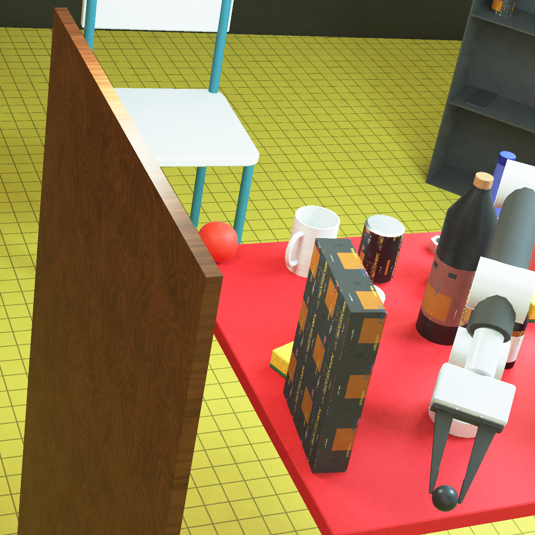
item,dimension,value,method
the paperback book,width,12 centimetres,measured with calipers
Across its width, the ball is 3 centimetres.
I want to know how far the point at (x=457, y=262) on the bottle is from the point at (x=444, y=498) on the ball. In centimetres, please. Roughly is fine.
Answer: 49 centimetres
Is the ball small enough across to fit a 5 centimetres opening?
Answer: Yep
